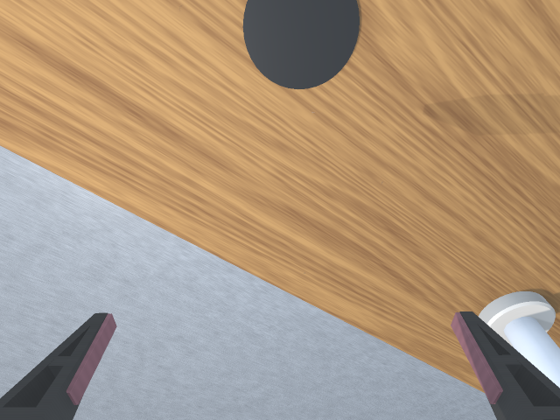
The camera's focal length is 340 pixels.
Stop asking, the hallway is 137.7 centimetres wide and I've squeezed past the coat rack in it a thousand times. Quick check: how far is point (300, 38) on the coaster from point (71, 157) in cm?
23 centimetres
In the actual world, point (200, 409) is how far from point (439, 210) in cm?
204.9 centimetres
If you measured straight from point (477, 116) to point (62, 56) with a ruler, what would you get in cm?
35.5 centimetres
